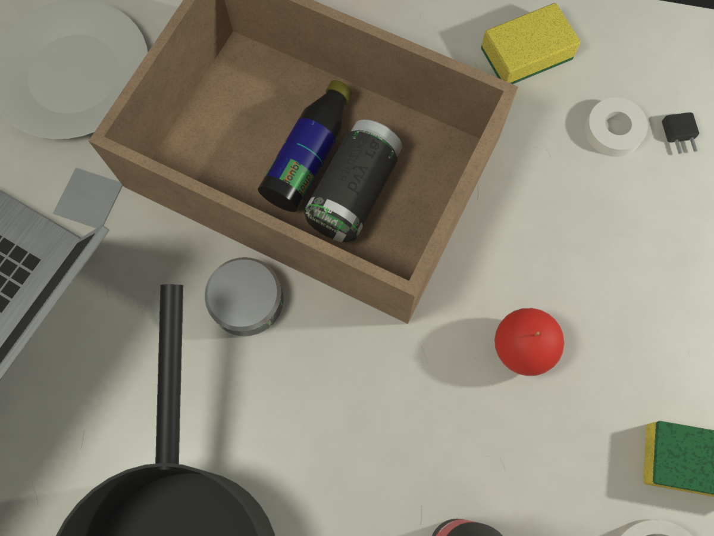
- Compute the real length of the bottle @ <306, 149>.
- That's around 169 millimetres.
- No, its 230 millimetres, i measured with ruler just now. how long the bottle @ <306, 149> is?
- 230 millimetres end to end.
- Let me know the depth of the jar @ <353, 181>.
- It's 1105 millimetres away.
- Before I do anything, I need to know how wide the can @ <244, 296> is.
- 114 millimetres
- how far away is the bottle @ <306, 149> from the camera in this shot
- The camera is 1146 millimetres from the bottle @ <306, 149>.
